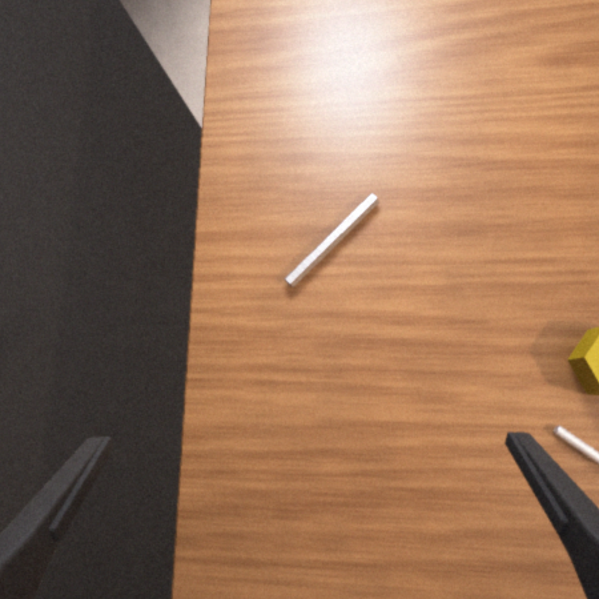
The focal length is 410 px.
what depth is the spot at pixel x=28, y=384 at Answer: ~462 mm
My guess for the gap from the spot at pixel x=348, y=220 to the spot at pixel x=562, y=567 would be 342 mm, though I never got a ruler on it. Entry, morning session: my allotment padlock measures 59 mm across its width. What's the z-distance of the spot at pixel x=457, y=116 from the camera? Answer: ~282 mm
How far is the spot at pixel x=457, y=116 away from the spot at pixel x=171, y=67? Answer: ~1492 mm
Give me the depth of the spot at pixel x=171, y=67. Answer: ~1498 mm
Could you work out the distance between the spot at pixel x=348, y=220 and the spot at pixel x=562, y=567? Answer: ~238 mm
